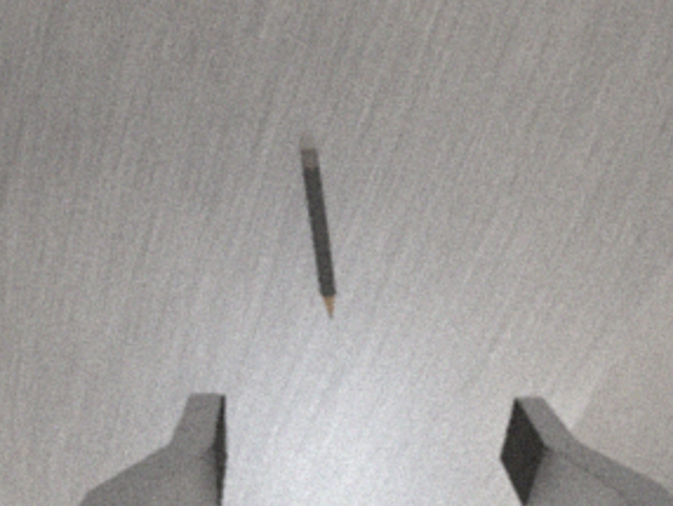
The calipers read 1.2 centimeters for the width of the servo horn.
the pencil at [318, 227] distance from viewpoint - 35.4 centimeters.
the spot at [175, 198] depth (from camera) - 35.2 centimeters.
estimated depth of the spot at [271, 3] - 31.9 centimeters.
